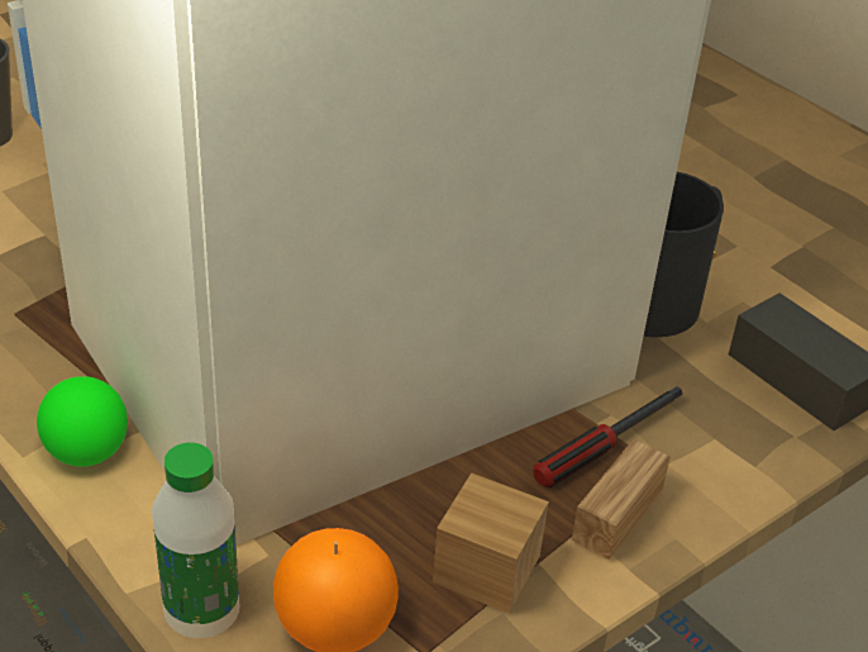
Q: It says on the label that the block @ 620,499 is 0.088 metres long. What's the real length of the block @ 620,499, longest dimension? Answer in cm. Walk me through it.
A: Physical size ≈ 8.8 cm (your figure)
There's nothing to calculate: the length is 8.8 cm.
